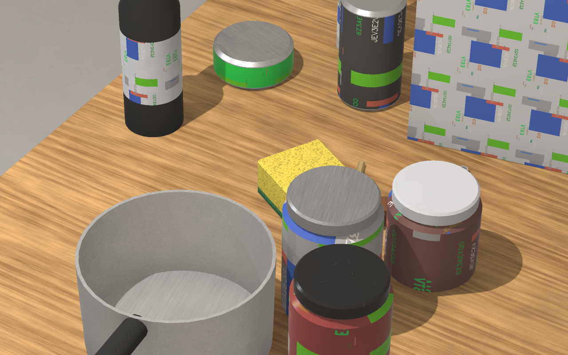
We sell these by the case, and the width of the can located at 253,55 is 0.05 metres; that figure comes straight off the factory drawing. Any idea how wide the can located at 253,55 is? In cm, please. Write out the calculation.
True span = 5.0 cm (from the question)
There's nothing to calculate: the width is 5.0 cm.
